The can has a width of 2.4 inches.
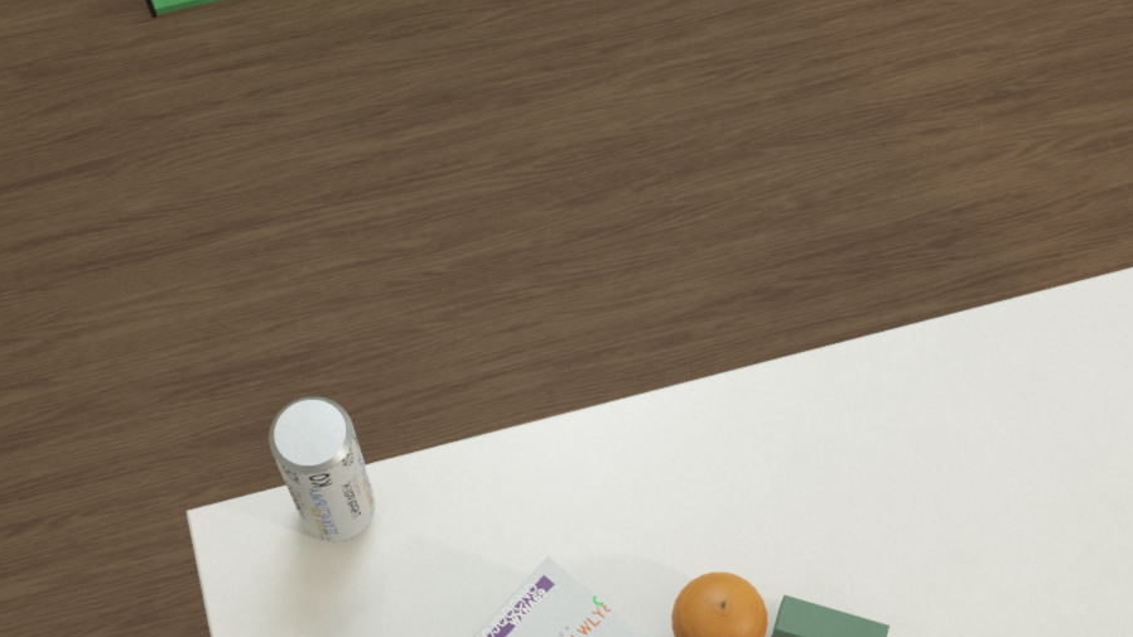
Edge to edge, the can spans 2.4 inches.
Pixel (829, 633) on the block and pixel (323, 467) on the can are 16 inches apart.
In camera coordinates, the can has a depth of 48.1 inches.
